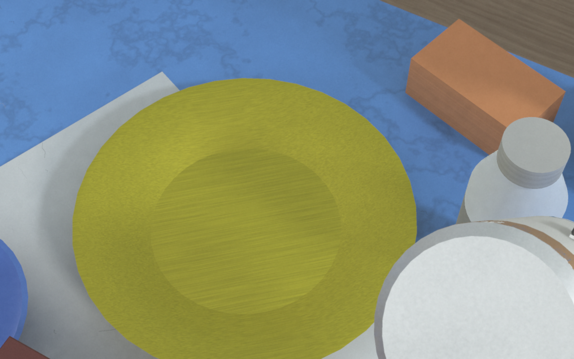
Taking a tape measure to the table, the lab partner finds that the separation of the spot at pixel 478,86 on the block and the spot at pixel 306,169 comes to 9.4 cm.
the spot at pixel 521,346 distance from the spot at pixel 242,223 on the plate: 23.6 cm
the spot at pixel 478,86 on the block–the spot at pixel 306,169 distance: 9.4 cm
